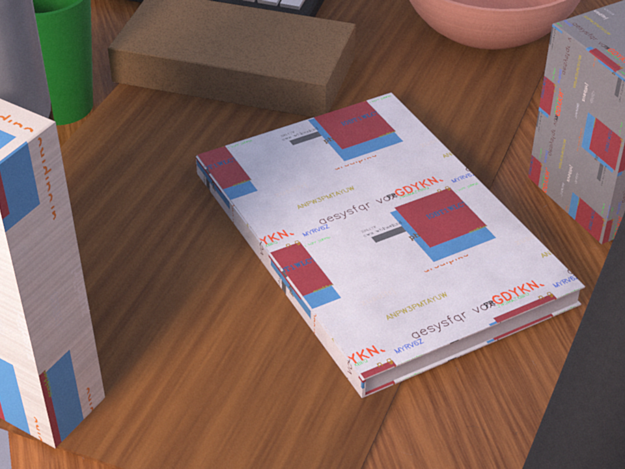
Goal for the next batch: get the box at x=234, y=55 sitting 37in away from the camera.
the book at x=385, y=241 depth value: 29.2in
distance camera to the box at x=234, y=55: 34.2in
